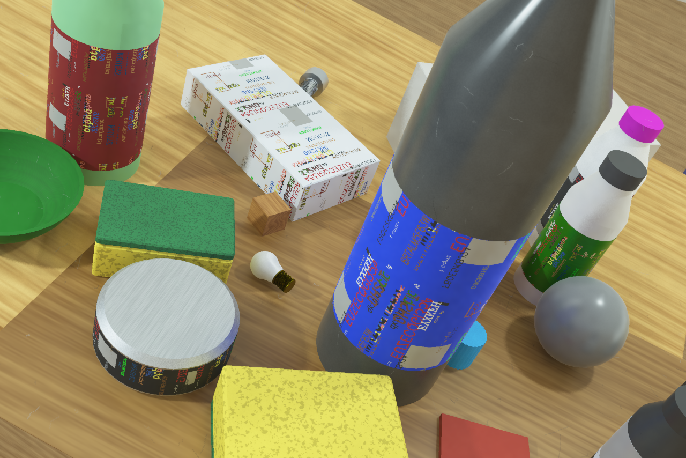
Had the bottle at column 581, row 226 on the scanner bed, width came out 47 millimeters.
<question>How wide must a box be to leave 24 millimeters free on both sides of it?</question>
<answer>95 millimeters</answer>
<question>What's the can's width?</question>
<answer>81 millimeters</answer>
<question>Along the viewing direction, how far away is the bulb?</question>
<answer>528 millimeters</answer>
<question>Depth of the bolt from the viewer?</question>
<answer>715 millimeters</answer>
